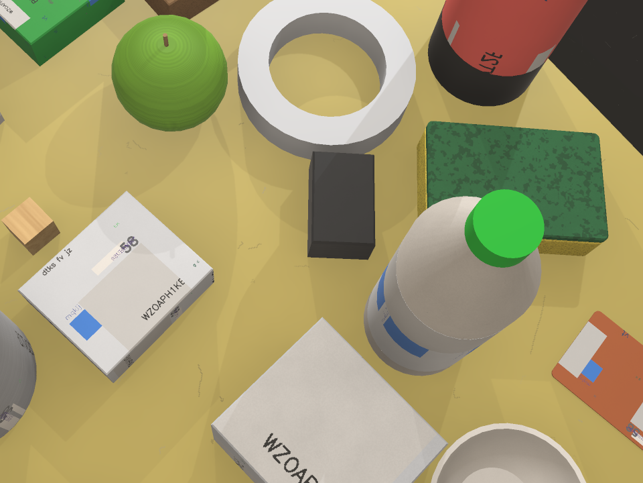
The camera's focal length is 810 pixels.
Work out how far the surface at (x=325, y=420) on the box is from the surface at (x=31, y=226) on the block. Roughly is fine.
~21 centimeters
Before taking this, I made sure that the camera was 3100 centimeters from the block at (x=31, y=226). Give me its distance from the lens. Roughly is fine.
That 3100 centimeters doesn't fit this picture. I'd estimate 47 centimeters.
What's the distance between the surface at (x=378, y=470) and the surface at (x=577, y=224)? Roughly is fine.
~20 centimeters
